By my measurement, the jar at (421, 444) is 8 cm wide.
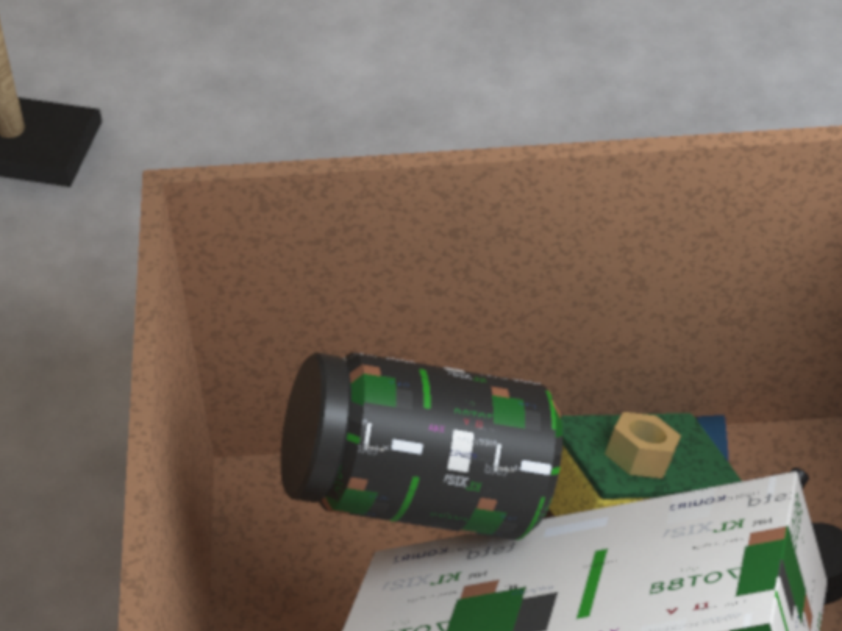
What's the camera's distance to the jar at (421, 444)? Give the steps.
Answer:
True size ≈ 8.0 cm (from the question)
Edges: (409, 524), (433, 366)
Size in the image = sqrt((433 - 409)^2 + (524 - 366)^2) = 160 px
Focal length ≈ 3370 px
Depth = focal length * true size / size in the image = 3370 * 8.0 / 160 = 168.5 cm
